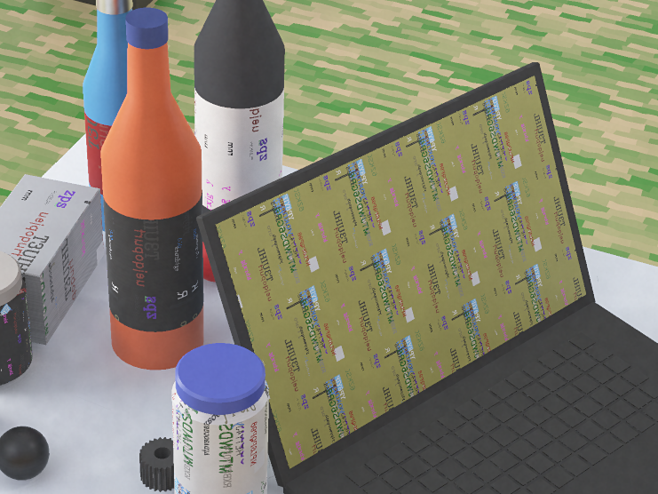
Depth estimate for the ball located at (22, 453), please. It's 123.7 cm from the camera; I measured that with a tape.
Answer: 123.7 cm
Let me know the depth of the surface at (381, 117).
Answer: 333.9 cm
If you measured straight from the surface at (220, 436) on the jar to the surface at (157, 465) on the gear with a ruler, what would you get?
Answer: 10.3 cm
